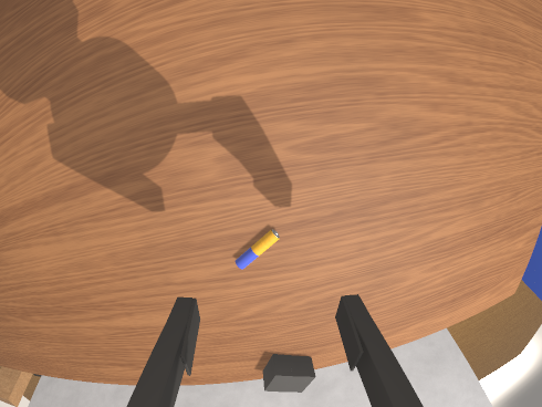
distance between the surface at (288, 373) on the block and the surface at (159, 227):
0.228 m
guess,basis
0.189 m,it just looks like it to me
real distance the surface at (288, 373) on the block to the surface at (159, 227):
0.228 m
